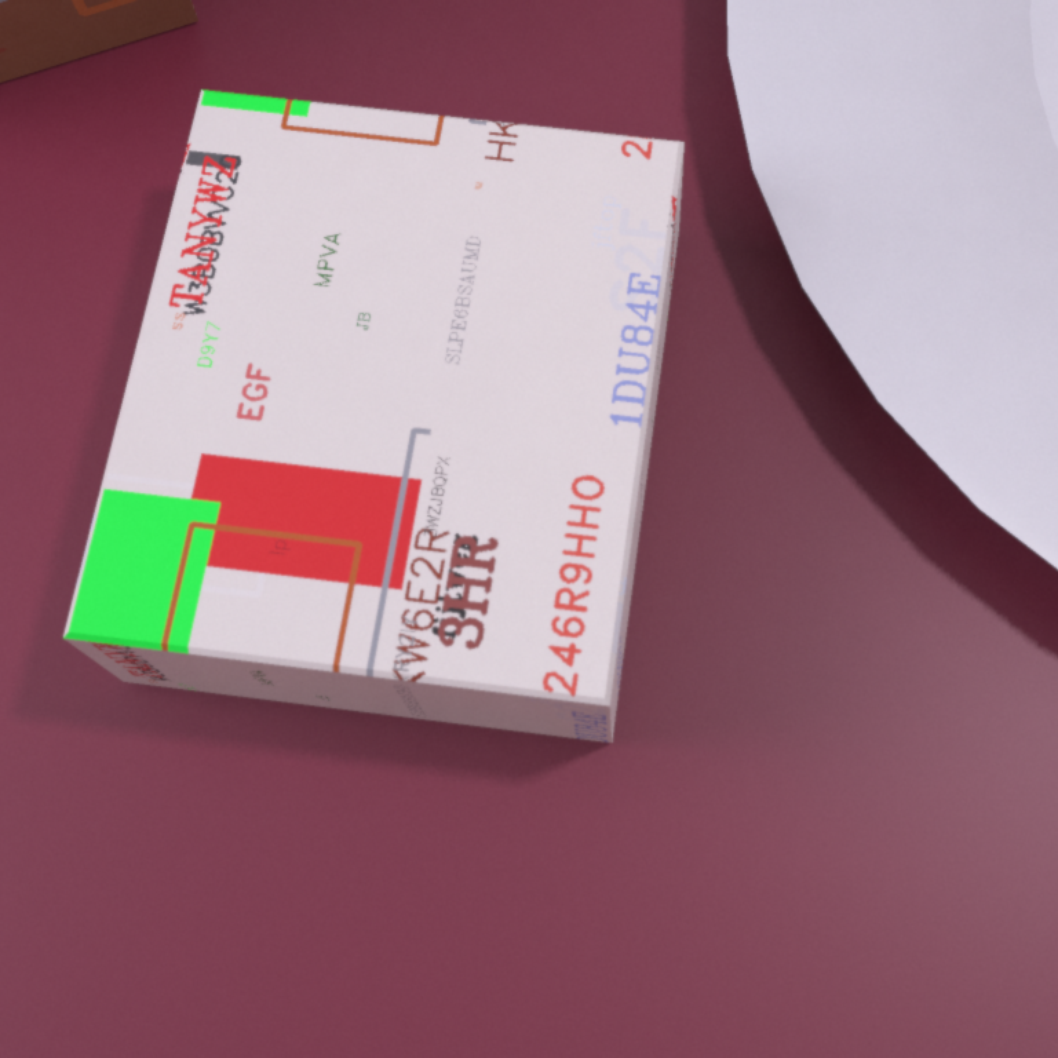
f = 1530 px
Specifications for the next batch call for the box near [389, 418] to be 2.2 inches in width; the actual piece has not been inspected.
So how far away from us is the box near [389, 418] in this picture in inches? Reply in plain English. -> I'd estimate 8.6 inches.
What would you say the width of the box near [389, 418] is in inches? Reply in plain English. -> 3 inches
